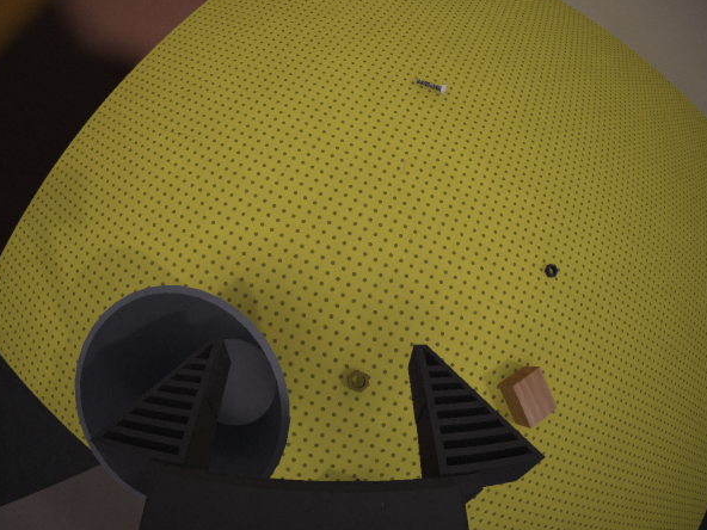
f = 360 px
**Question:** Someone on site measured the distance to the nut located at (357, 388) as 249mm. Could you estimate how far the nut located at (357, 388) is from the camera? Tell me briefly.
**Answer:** The depth is 249mm.

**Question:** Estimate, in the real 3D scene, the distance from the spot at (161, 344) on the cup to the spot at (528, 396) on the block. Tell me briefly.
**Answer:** Straight line: 256mm.

